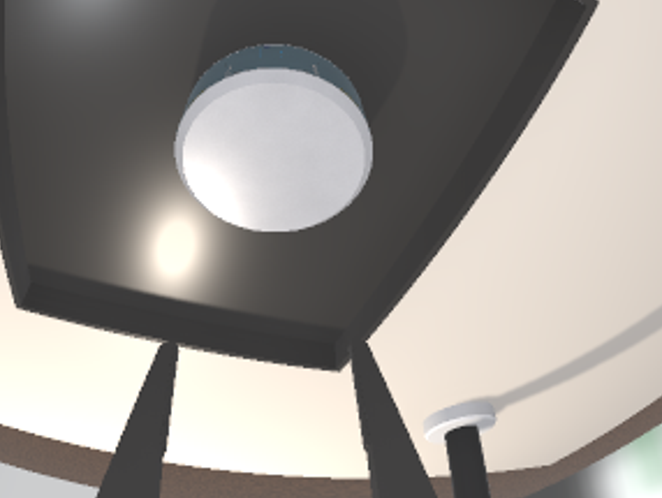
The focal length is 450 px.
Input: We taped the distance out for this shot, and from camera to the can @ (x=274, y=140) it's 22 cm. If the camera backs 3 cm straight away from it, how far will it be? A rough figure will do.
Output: That would be 25 cm.
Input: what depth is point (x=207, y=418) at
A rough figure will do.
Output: Depth: 59 cm.
